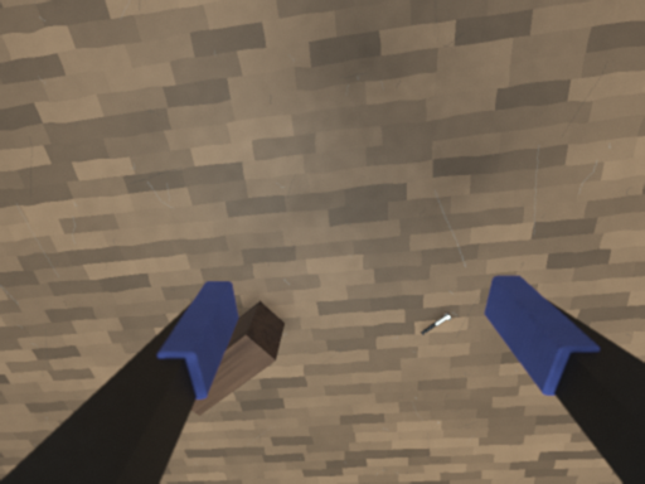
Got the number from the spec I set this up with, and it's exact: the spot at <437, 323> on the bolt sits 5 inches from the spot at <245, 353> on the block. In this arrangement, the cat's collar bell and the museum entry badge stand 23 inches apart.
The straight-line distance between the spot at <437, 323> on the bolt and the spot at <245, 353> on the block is 5 inches.
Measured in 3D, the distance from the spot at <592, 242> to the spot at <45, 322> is 15 inches.
